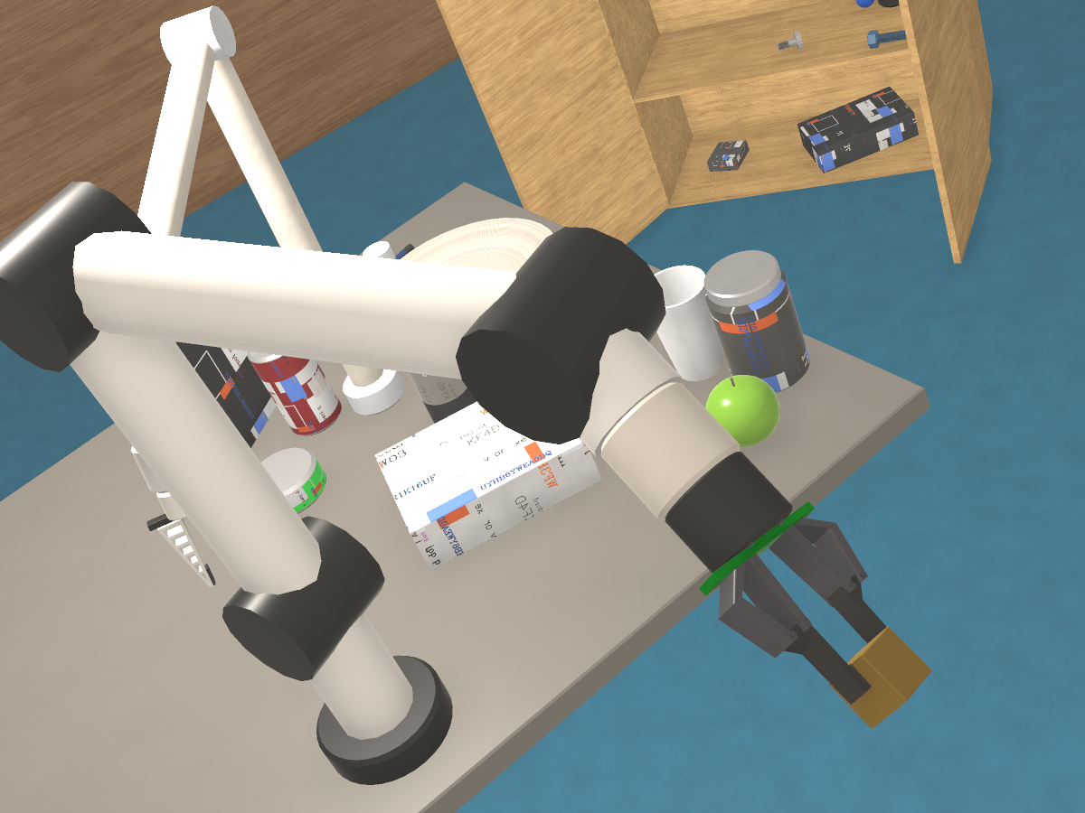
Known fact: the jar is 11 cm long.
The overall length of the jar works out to 11 cm.
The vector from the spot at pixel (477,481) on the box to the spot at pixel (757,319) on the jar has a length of 24 cm.
